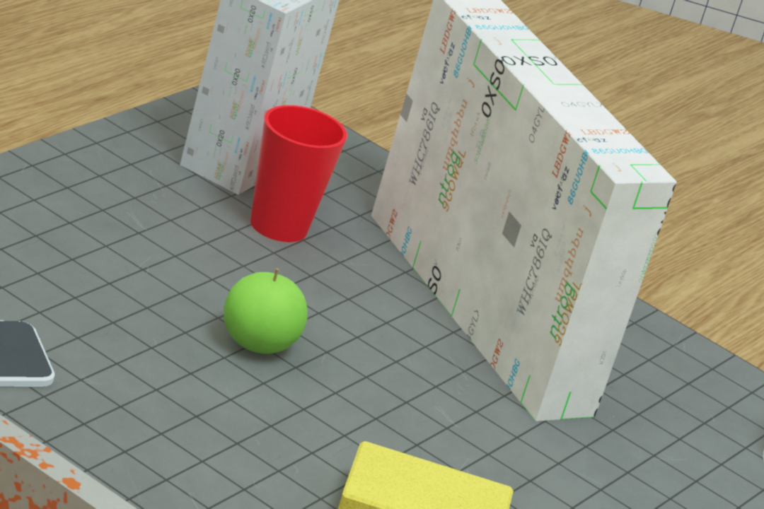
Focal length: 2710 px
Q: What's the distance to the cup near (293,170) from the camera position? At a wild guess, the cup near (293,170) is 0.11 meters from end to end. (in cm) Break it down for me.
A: Actual size ≈ 10.9 cm
Endpoints: (262, 234), (312, 108)
Size in the image = √((312 − 262)² + (234 − 108)²) = 136 px
Depth = focal length × actual size ÷ size in the image = 2710 × 10.9 ÷ 136 = 217.2 cm
